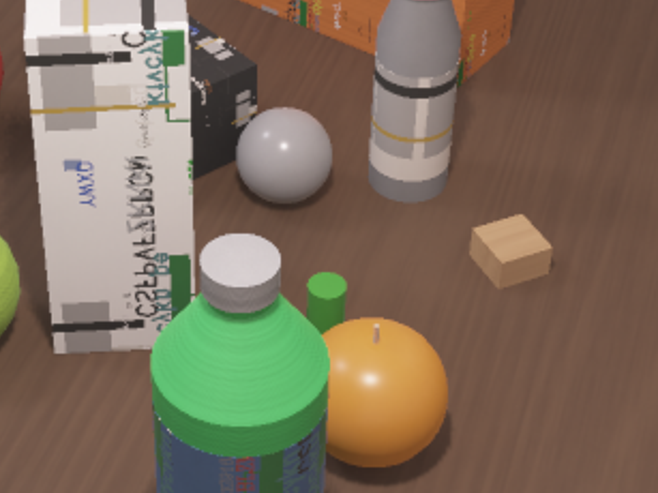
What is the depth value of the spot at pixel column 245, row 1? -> 1042mm
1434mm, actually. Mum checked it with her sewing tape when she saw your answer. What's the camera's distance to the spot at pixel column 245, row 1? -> 1434mm
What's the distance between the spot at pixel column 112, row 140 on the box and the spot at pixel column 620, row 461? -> 379mm
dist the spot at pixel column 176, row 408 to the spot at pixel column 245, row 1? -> 665mm
